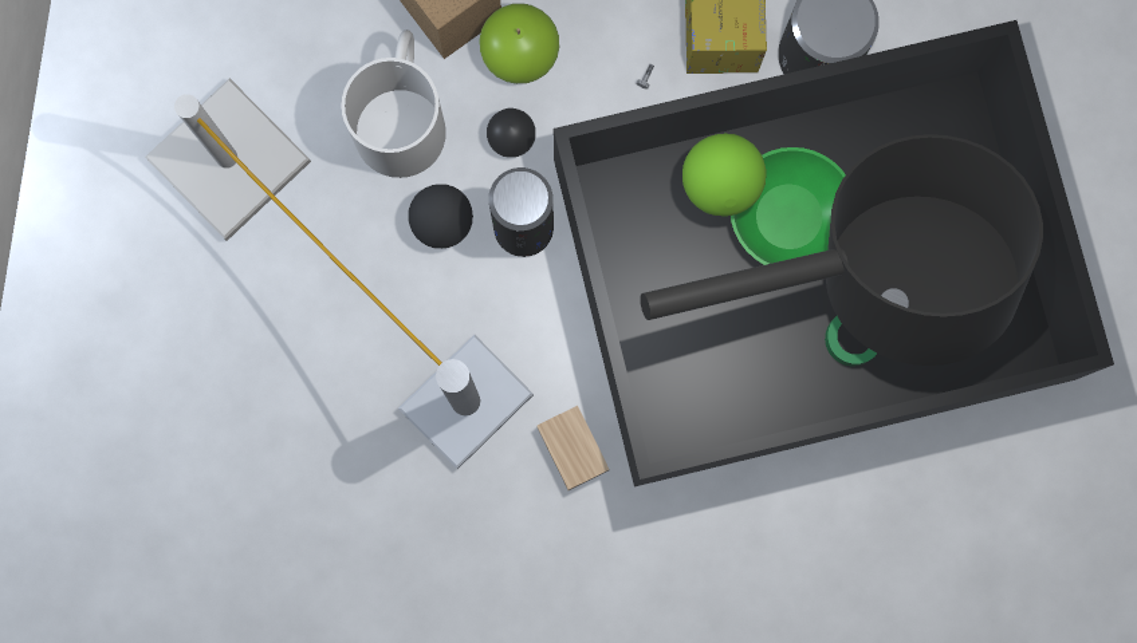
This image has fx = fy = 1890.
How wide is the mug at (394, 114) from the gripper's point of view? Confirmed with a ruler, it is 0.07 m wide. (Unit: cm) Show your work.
Physical size = 7.0 cm (from the question)
There's nothing to calculate: the width is 7.0 cm.
